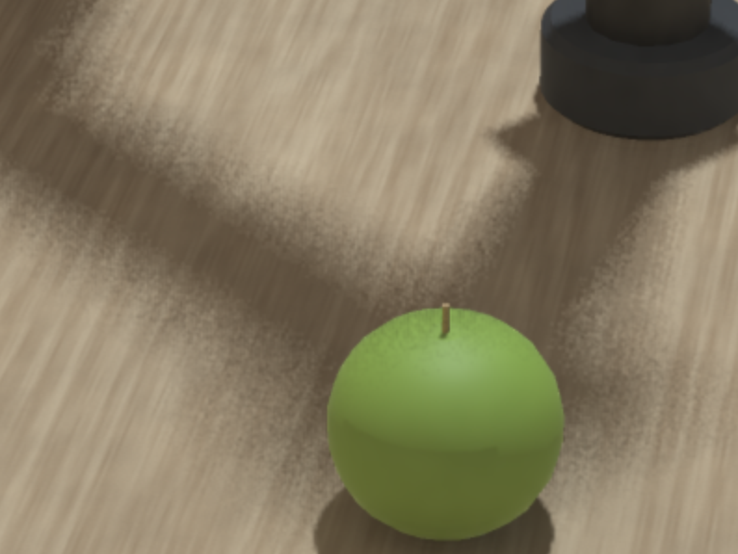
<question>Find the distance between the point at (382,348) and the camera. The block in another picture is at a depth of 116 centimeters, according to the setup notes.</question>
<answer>116.7 centimeters.</answer>
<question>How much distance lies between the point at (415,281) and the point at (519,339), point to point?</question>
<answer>15.9 centimeters.</answer>
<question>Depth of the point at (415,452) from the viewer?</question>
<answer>114.9 centimeters.</answer>
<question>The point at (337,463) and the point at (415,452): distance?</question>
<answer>3.7 centimeters.</answer>
